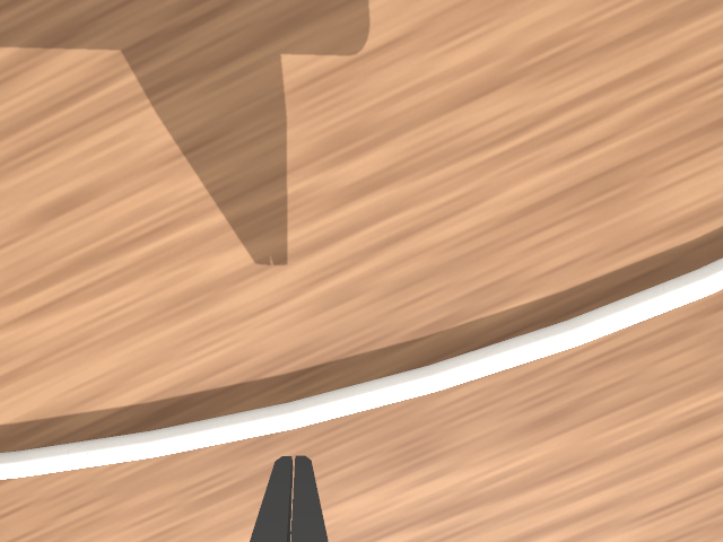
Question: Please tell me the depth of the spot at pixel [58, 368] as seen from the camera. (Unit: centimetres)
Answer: 16.4 centimetres

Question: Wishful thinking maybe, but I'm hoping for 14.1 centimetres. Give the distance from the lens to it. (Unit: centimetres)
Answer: 16.4 centimetres

